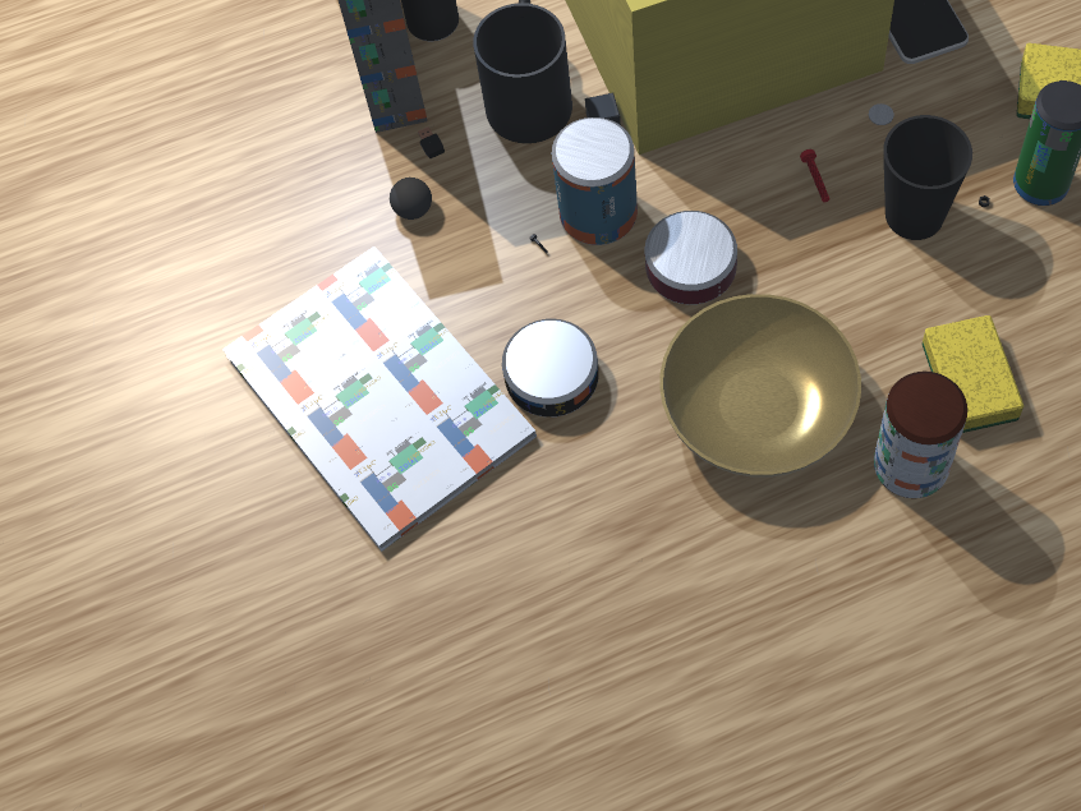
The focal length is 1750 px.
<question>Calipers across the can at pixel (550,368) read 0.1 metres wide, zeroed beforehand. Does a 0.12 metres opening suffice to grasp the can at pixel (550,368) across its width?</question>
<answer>yep</answer>
